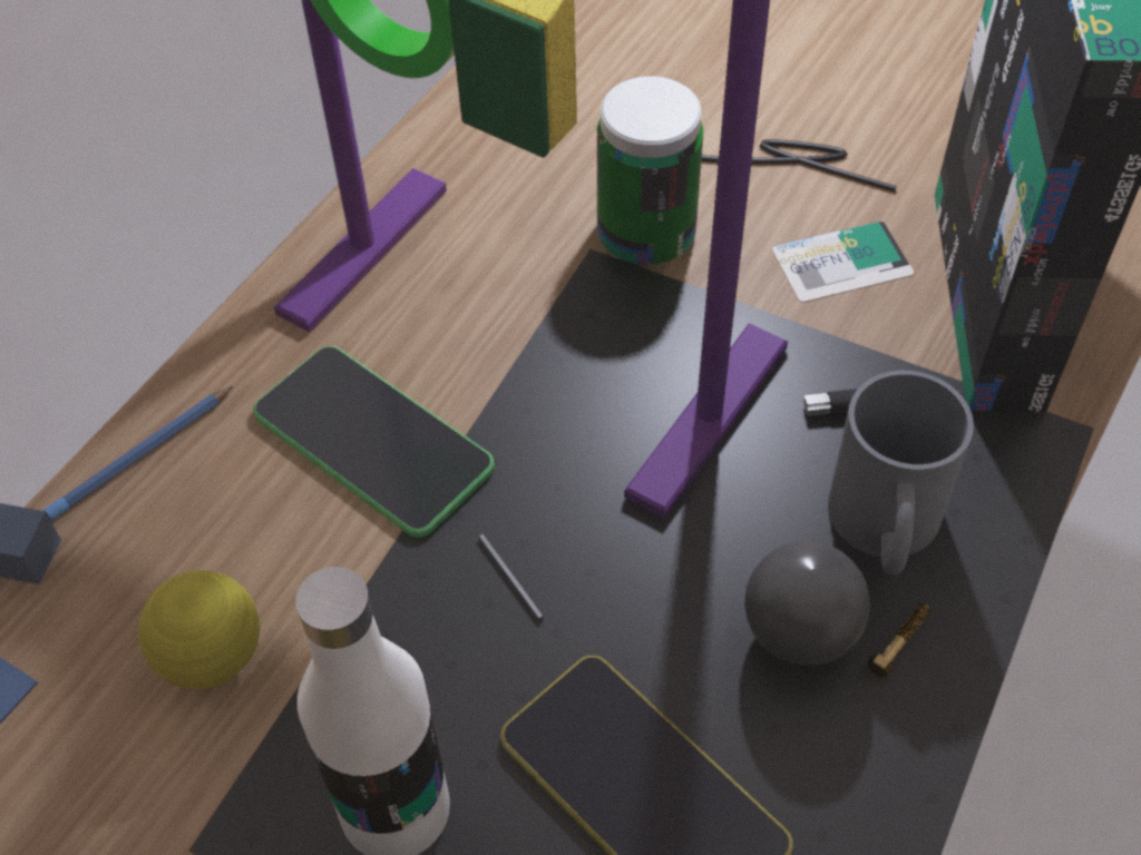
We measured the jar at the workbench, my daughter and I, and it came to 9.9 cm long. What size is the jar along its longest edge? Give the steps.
Actual size ≈ 9.9 cm (as stated)
Answer: 9.9 cm
